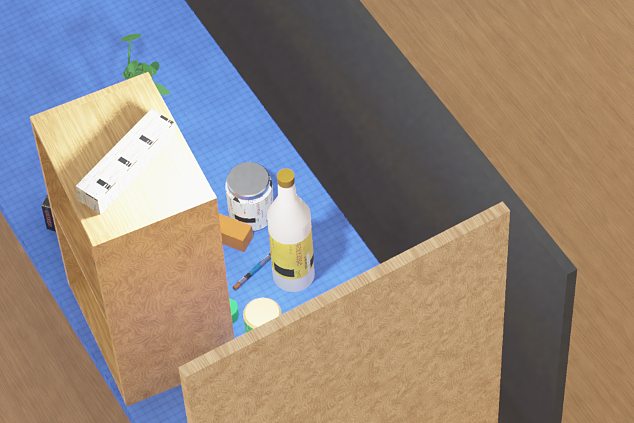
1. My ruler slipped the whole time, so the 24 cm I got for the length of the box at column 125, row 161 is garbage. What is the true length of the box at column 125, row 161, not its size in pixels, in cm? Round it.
20
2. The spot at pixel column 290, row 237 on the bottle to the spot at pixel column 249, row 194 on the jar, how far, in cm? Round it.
17
